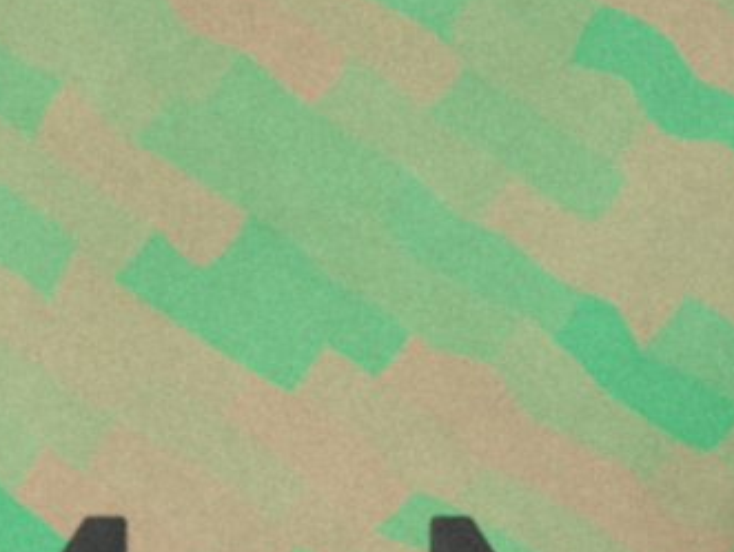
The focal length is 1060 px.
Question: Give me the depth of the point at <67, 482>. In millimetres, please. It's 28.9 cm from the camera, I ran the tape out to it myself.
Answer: 289 millimetres.

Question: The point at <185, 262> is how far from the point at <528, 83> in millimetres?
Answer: 103 millimetres.

